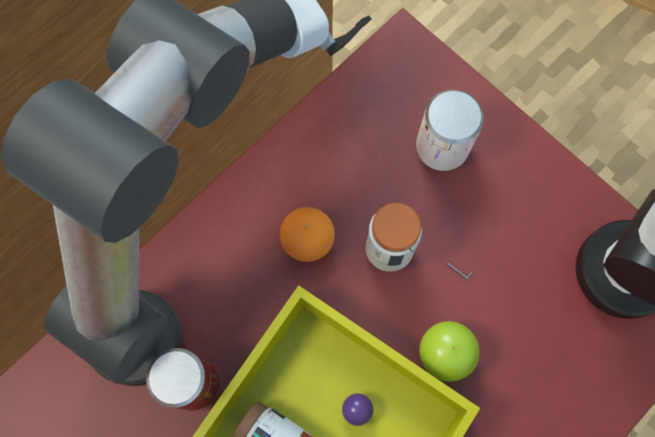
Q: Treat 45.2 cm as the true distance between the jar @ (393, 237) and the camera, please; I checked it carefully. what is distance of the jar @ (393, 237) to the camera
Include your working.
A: Depth ≈ 45.2 cm (your figure)
No estimate is needed, so the answer is 45.2 cm.
